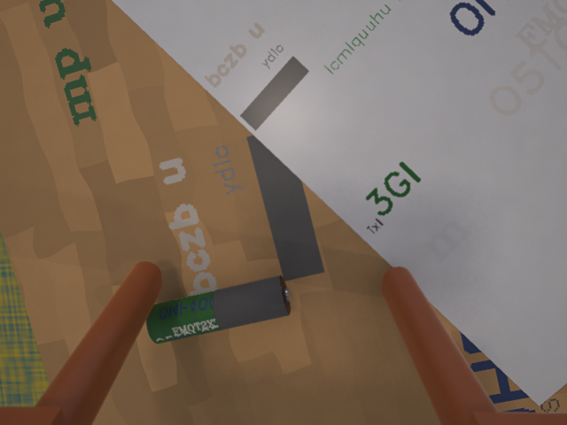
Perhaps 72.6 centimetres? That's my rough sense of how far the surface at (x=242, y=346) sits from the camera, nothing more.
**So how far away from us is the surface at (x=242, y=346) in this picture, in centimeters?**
About 14.2 centimetres.

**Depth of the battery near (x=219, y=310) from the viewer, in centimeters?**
About 12.6 centimetres.

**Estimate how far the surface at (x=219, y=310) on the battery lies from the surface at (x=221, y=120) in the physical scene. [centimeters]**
About 6.7 centimetres.

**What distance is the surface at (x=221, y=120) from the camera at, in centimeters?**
About 13.3 centimetres.

